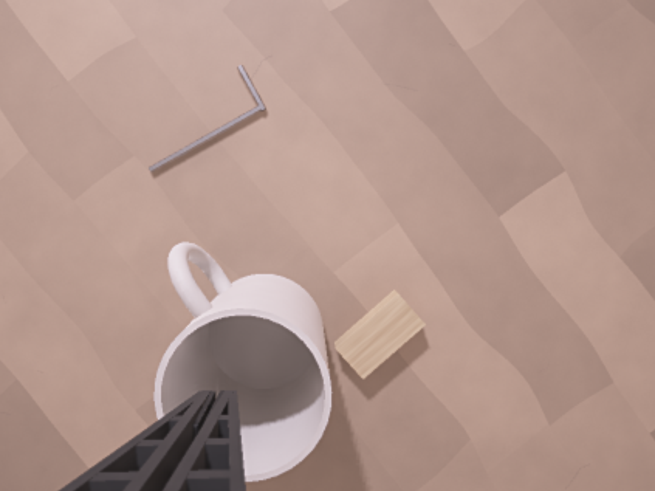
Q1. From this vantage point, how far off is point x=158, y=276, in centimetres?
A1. 29.7 centimetres

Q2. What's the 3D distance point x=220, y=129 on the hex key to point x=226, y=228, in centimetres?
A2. 6.5 centimetres

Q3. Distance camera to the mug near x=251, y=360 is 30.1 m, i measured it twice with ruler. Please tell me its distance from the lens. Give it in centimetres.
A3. Roughly 30.1 centimetres. The 30.1 m figure must have the wrong number or unit.

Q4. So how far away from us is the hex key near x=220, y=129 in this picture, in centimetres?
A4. 28.6 centimetres

